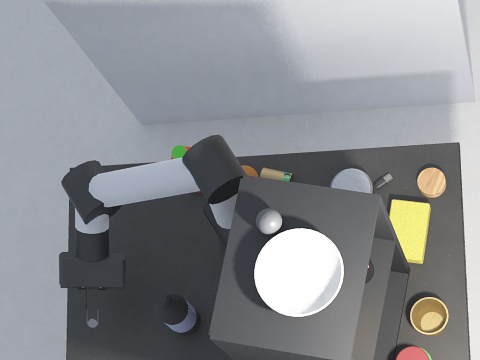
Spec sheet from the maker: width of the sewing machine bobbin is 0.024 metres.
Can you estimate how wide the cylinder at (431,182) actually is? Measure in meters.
0.05 metres.
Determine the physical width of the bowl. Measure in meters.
0.14 metres.
